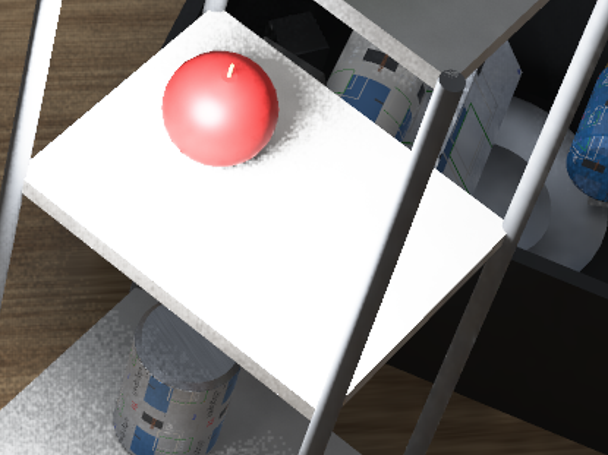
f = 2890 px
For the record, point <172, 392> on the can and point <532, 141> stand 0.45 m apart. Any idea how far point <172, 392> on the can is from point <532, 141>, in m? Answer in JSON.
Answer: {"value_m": 0.45}
